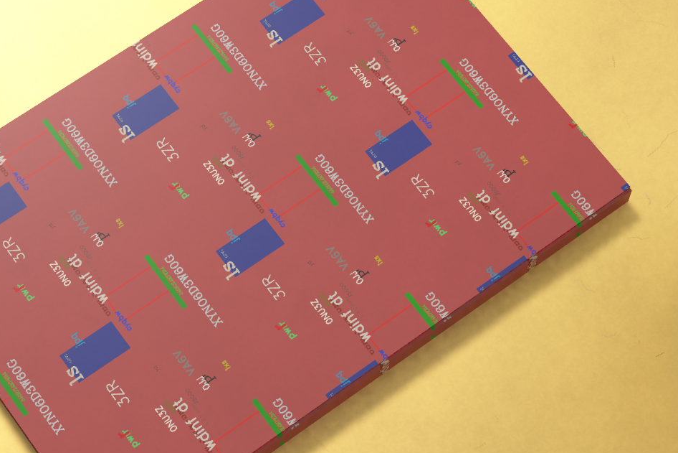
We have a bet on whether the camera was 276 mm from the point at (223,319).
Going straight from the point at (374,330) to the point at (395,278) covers 18 mm.
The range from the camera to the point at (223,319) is 597 mm.
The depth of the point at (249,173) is 616 mm.
